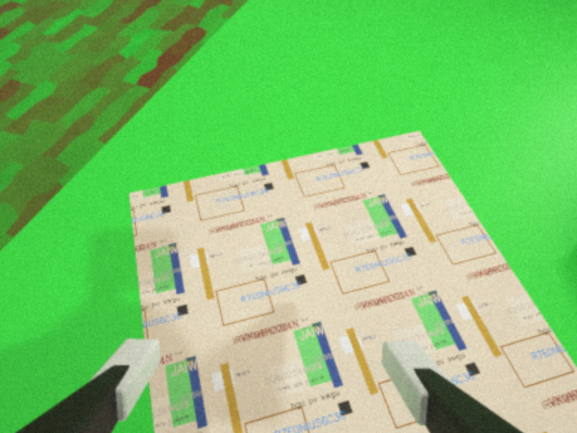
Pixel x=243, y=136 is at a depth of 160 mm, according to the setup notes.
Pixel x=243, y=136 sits 160 mm from the camera.
